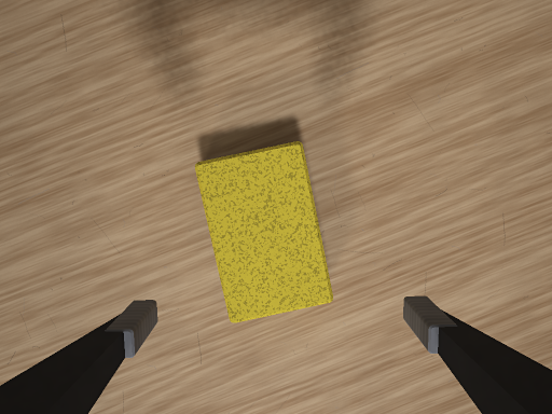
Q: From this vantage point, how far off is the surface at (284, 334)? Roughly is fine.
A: 11 inches
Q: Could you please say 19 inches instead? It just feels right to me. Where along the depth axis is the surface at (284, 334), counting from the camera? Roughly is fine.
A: 11 inches
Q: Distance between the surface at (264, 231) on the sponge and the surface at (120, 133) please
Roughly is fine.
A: 5 inches
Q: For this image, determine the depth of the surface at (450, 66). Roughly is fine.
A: 11 inches
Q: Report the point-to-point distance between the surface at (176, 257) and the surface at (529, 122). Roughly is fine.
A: 10 inches
